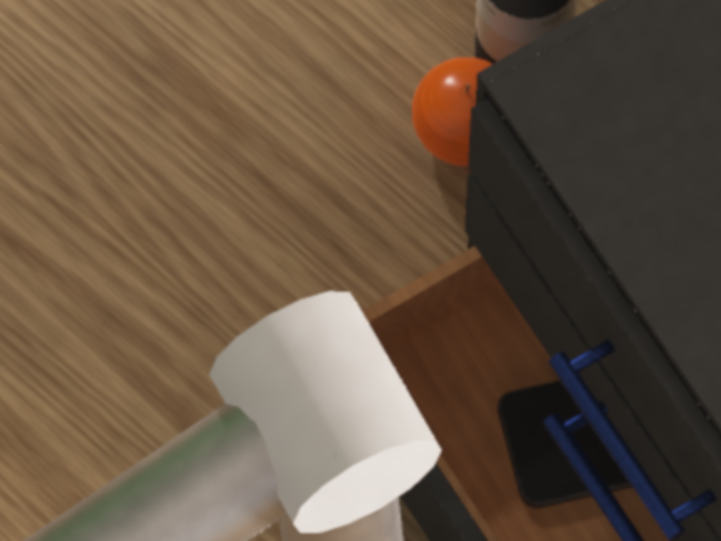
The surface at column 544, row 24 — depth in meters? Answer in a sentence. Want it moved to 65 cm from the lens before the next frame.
The camera is 4.01 metres from the surface at column 544, row 24.
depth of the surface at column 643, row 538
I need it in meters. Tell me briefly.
Somewhere near 3.99 metres.
